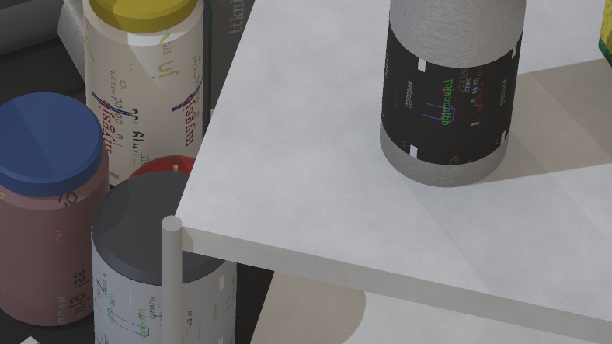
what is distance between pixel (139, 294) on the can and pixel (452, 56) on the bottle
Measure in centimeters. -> 32 cm
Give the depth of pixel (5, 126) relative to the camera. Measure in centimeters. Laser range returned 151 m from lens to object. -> That 151 m doesn't fit this picture. I'd estimate 151 cm.
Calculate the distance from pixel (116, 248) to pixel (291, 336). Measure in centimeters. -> 13 cm
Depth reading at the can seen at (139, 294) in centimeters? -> 148 cm
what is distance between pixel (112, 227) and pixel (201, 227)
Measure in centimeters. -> 24 cm
